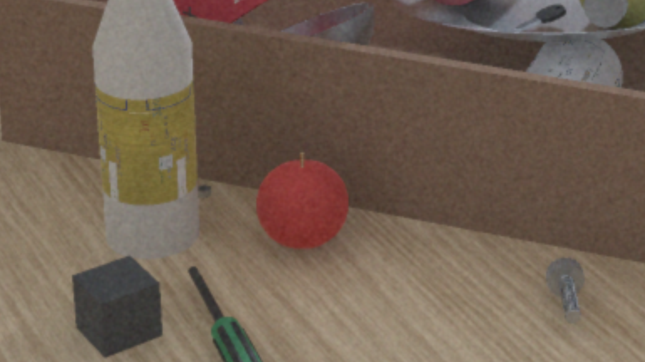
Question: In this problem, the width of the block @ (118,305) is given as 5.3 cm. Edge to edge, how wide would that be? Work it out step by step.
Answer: Physical span = 5.3 cm (from the question)
No estimate is needed, so the answer is 5.3 cm.
